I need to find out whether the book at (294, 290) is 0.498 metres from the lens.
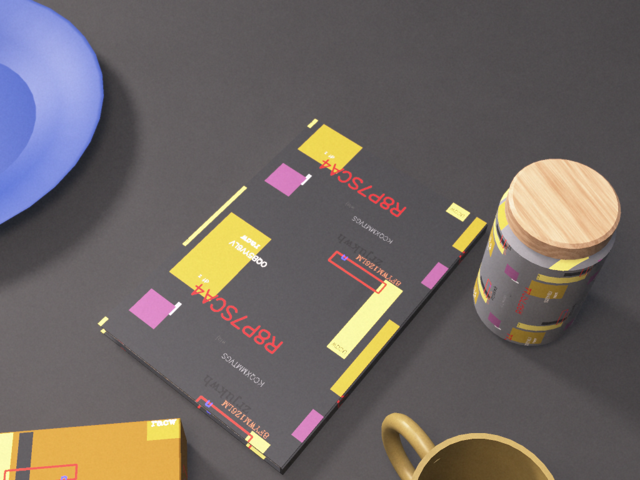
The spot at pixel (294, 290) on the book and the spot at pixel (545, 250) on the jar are 0.172 metres apart.
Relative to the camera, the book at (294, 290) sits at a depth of 0.588 metres.
